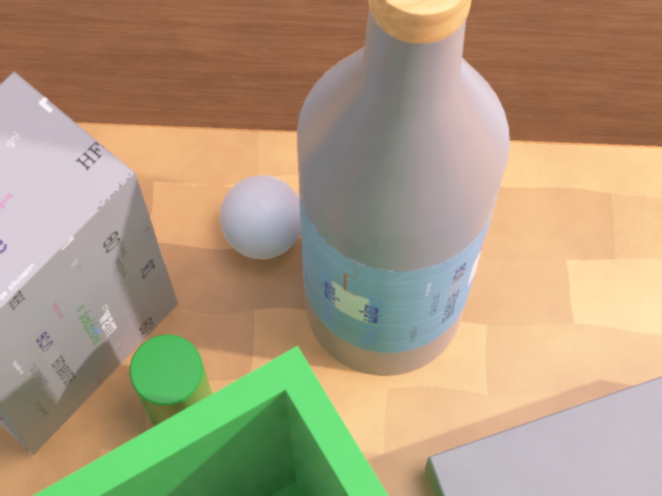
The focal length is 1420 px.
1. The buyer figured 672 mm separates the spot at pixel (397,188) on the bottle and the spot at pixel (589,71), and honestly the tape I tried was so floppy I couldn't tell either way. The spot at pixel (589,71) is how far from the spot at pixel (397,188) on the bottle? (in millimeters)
Around 628 mm, point to point.
